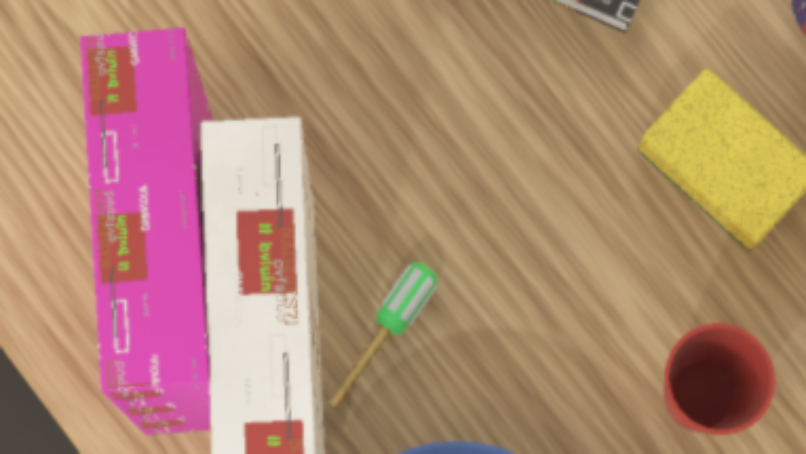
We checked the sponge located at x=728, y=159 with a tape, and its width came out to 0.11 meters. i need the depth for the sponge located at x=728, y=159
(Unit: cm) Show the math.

Physical size = 11.0 cm (your figure)
Edges: (671, 107), (785, 211)
Size in the image = sqrt((785 - 671)^2 + (211 - 107)^2) = 154 px
Focal length ≈ 2820 px
Depth = focal length * physical size / size in the image = 2820 * 11.0 / 154 = 201.4 cm
